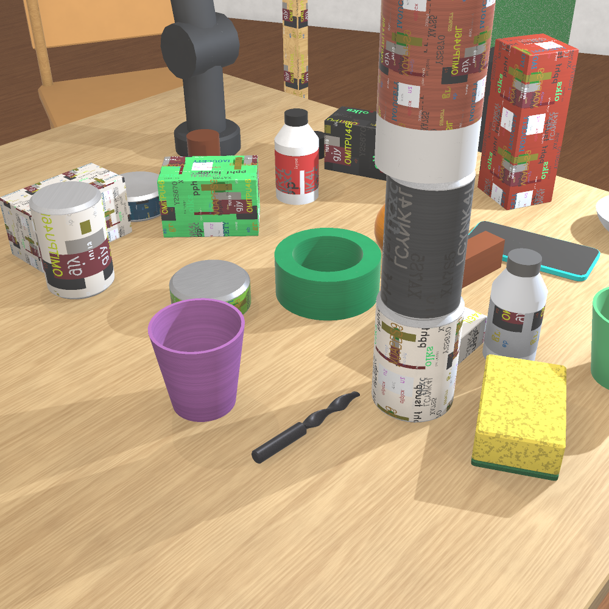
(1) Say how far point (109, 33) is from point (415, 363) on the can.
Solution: Straight line: 177.6 centimetres.
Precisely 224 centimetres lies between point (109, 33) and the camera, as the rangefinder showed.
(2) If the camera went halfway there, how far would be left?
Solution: That would be 112 centimetres.
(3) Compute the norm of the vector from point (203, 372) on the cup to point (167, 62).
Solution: It comes to 64.3 centimetres.
